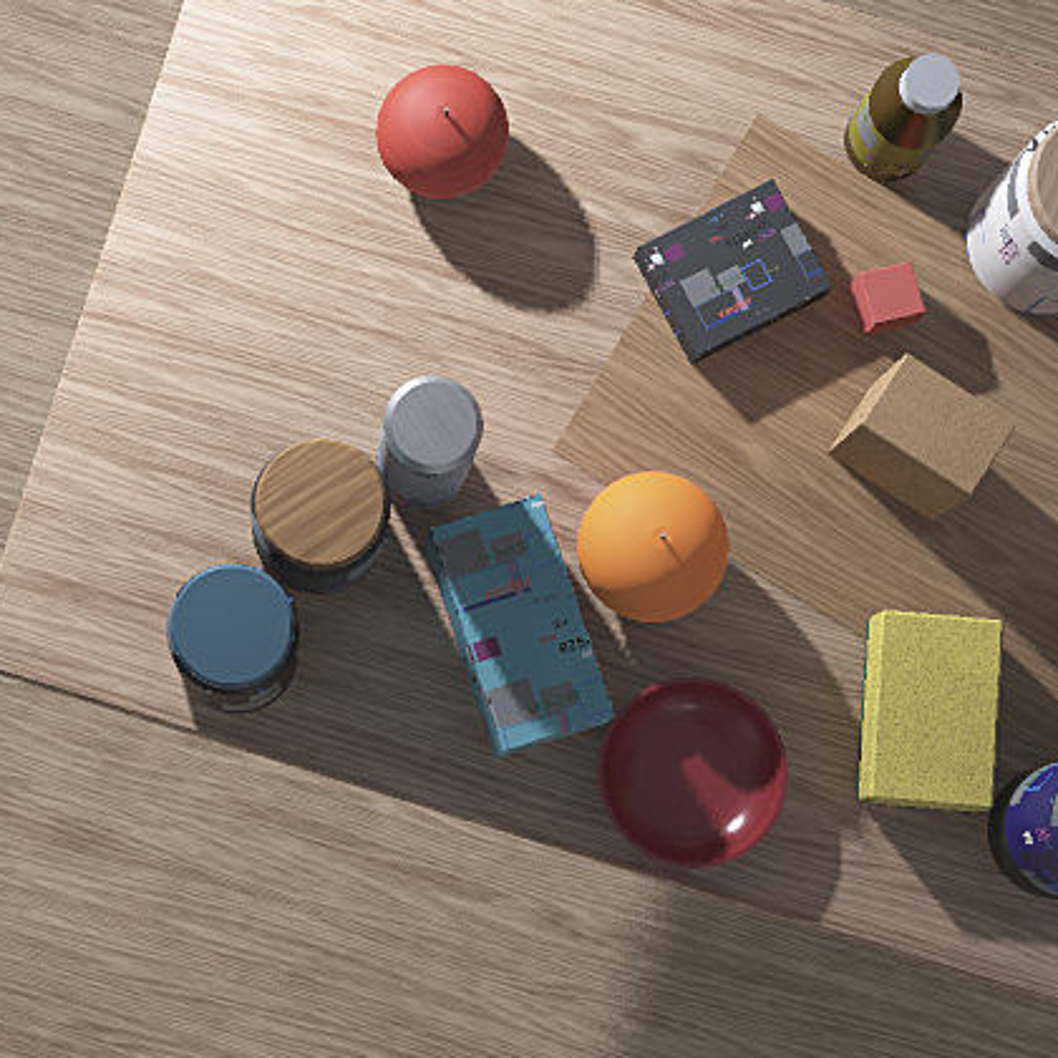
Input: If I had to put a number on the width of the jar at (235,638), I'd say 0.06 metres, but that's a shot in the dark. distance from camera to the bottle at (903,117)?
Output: Somewhere near 1.5 metres.
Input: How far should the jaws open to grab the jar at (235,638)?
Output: I'd put it at 0.07 metres.
